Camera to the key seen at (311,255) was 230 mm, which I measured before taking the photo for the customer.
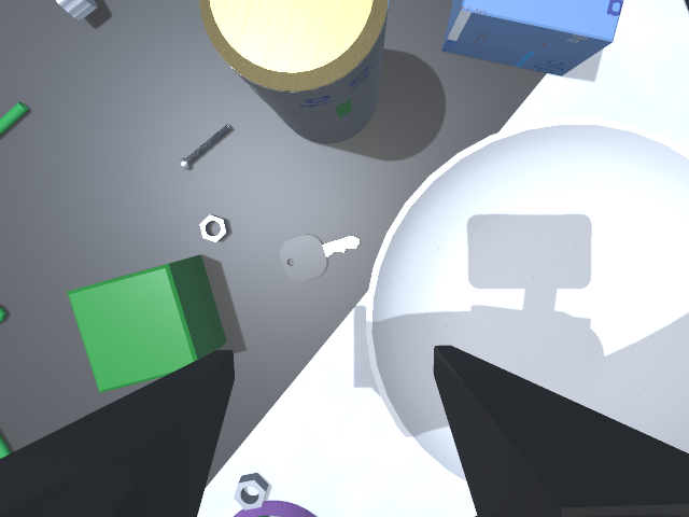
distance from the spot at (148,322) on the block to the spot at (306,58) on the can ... 123 mm
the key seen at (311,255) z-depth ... 230 mm
